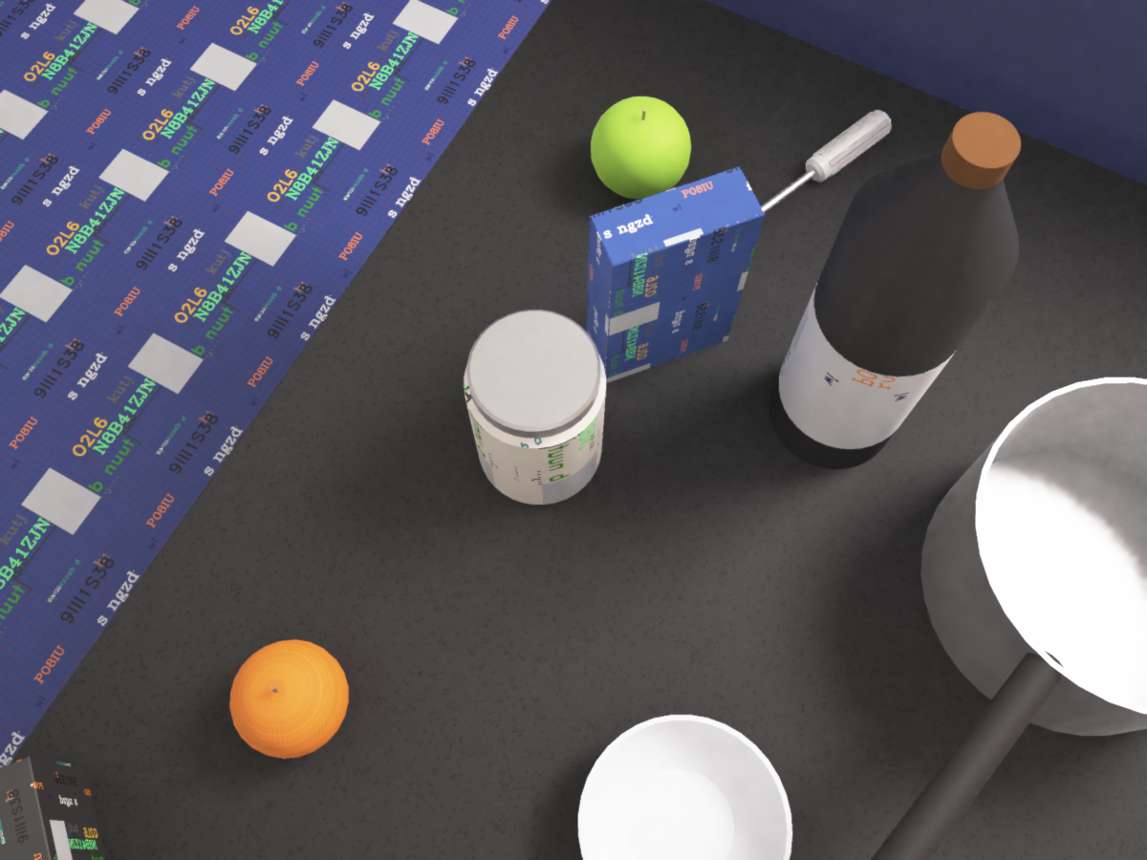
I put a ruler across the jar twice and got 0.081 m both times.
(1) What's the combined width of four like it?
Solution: Going by the figure you gave, it's 0.324 m.
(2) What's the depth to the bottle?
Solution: The depth is 0.536 m.
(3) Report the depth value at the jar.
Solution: It's 0.623 m away.
